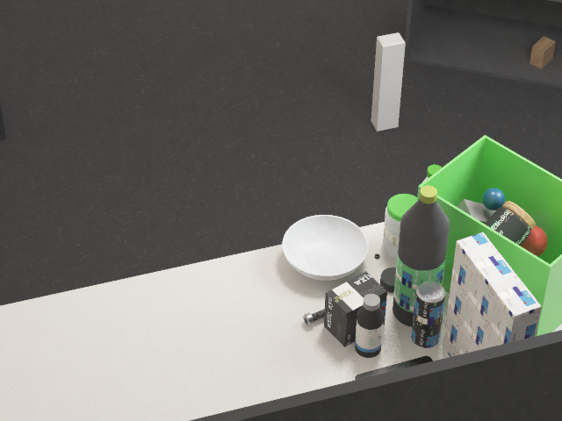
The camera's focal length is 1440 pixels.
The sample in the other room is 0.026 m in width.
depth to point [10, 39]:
4.49 m
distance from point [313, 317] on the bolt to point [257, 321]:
0.11 m
